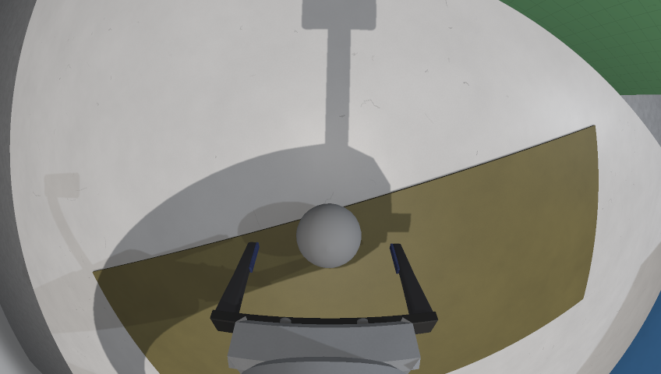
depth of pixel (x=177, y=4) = 145 millimeters
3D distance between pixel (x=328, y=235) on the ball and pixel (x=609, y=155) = 312 millimeters
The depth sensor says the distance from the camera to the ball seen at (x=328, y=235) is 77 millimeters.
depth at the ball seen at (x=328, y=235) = 77 millimeters
